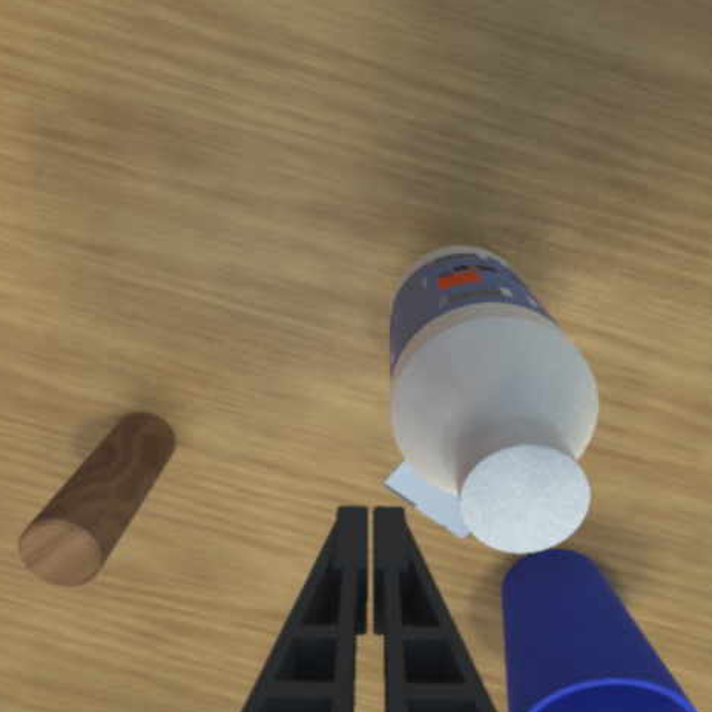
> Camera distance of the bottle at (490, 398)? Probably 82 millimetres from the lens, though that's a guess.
The distance from the camera to the bottle at (490, 398) is 152 millimetres.
